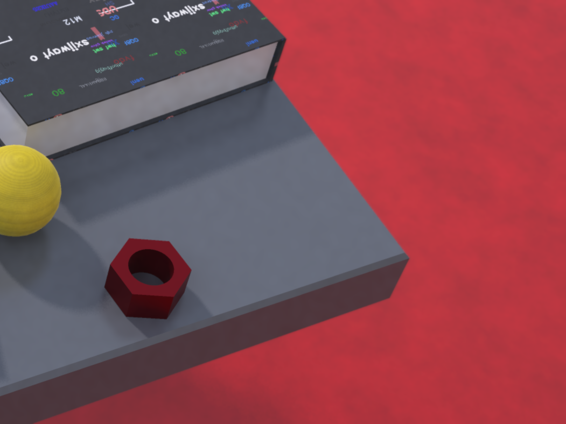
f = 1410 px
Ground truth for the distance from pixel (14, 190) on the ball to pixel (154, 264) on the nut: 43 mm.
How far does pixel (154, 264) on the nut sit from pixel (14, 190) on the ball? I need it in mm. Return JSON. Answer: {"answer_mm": 43}
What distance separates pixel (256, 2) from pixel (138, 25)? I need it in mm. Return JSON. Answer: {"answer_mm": 847}
